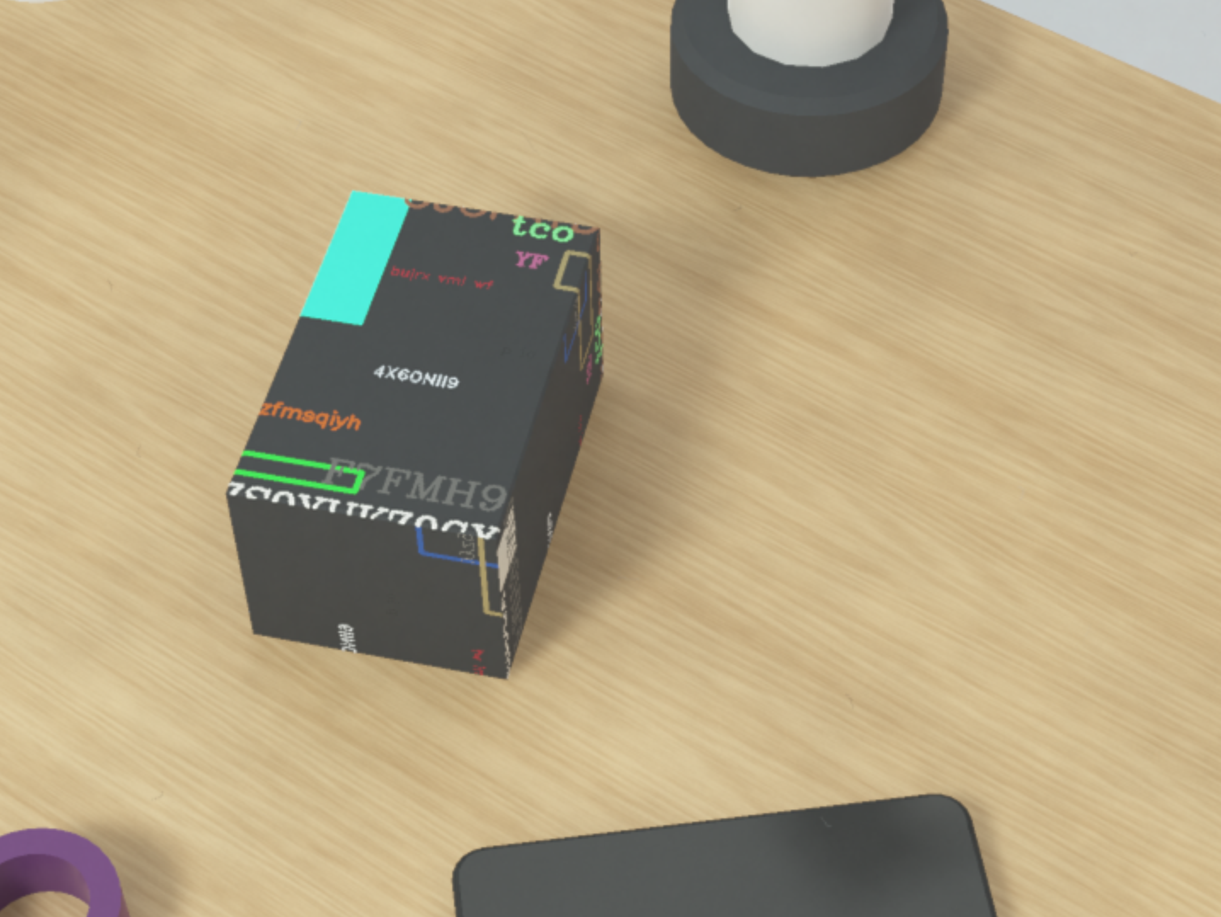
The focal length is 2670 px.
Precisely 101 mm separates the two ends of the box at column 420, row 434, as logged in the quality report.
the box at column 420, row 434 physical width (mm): 70
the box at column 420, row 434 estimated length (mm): 101
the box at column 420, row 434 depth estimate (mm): 548
